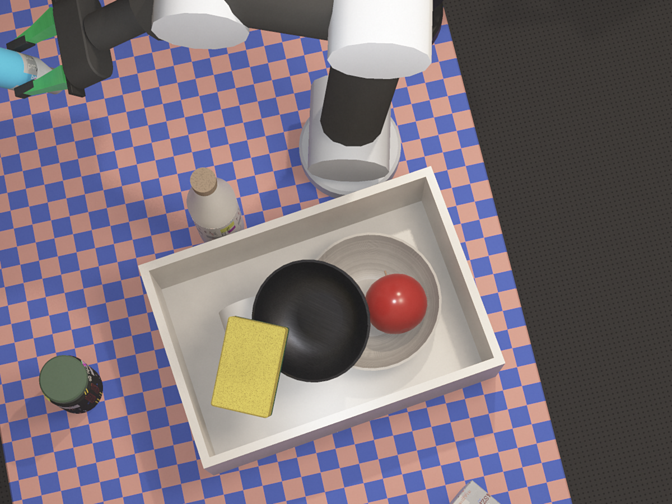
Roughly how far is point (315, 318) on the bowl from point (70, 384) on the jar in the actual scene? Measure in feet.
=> 1 foot.
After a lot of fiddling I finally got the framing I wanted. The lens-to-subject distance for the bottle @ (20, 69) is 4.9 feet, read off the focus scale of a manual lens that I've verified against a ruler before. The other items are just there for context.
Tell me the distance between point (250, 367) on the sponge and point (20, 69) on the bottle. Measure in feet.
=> 1.3 feet.
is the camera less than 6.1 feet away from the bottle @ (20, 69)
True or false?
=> True.
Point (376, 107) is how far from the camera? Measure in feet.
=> 4.9 feet.
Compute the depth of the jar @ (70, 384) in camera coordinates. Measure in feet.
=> 5.3 feet.
